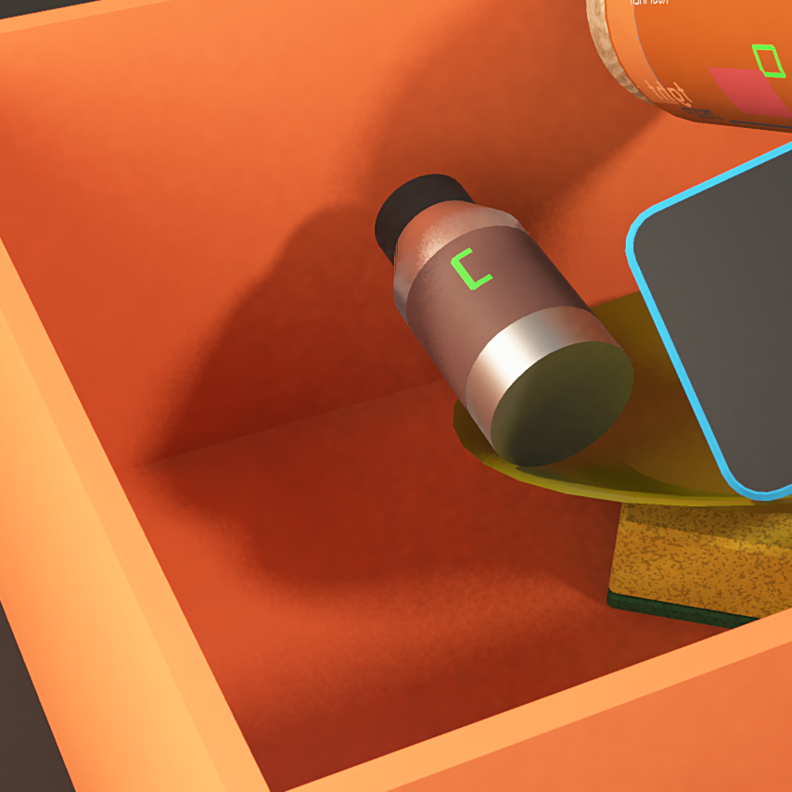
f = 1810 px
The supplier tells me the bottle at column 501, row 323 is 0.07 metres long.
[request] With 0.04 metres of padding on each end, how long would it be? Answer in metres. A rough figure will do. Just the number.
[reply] 0.15
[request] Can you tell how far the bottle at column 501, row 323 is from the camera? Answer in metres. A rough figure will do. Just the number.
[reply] 0.35
